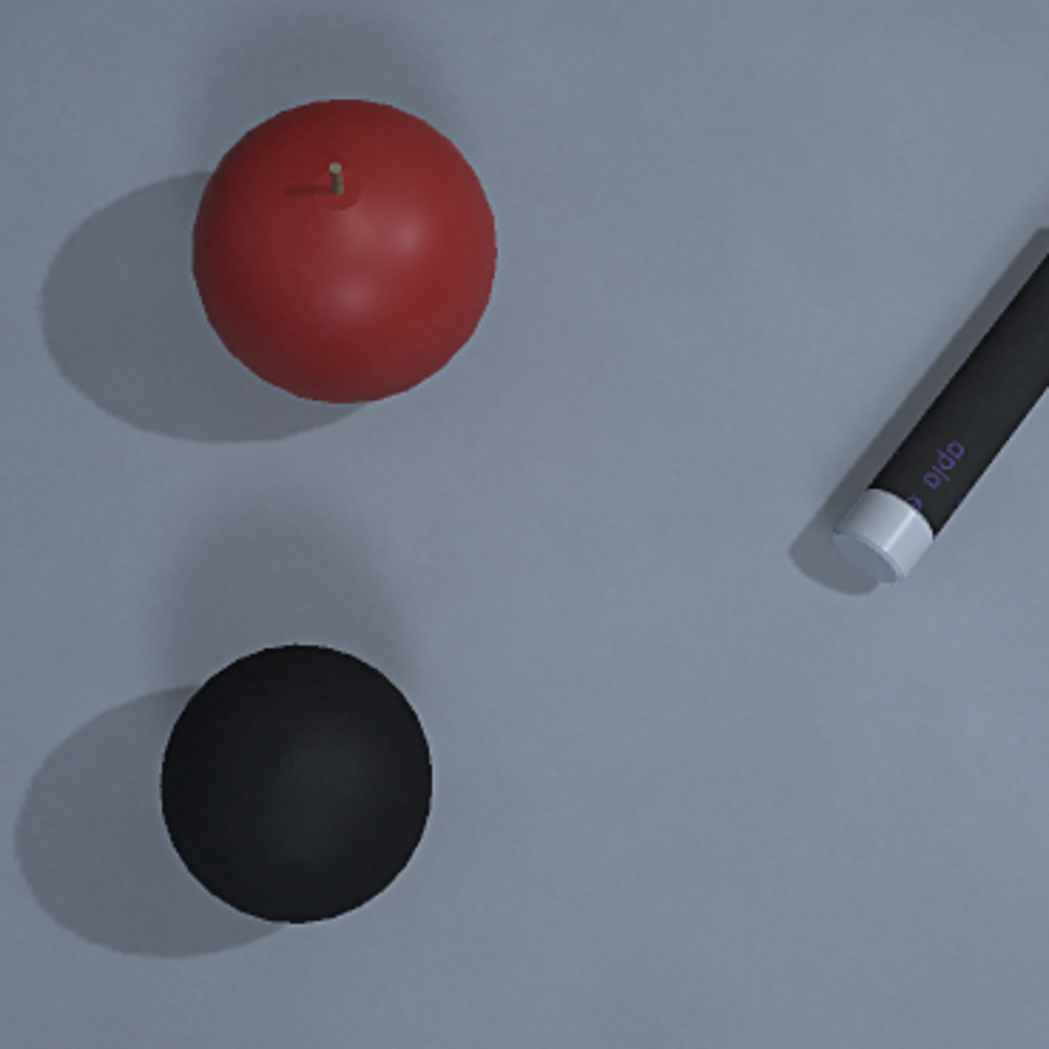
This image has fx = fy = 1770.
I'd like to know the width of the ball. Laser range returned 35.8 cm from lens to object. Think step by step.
Depth ≈ 35.8 cm (your figure)
Endpoints: (160, 784), (430, 784)
Apparent span = 430 - 160 = 270 px
Physical span = depth * apparent span / focal length = 35.8 * 270 / 1770 = 5.5 cm
